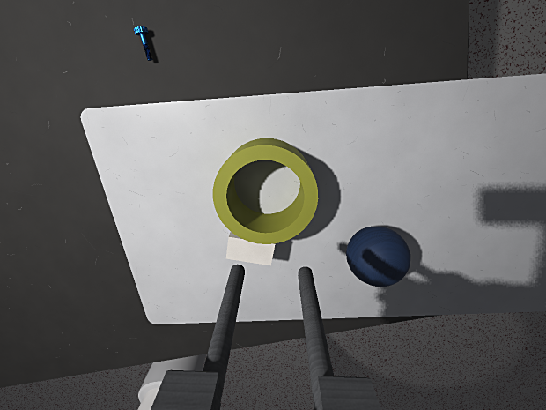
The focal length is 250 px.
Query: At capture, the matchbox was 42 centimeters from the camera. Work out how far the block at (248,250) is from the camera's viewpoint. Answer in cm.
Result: 28.3 centimetres.
